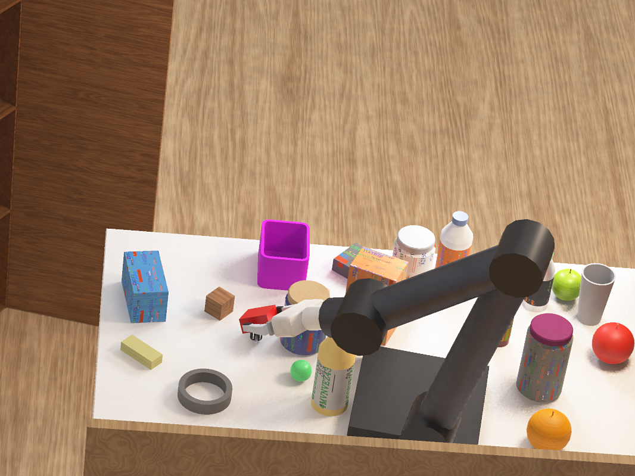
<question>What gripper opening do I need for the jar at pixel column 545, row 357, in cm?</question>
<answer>8cm.</answer>
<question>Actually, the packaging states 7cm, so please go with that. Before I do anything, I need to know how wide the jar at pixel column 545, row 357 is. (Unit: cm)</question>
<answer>7cm.</answer>
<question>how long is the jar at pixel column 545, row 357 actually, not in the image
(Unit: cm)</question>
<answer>14cm.</answer>
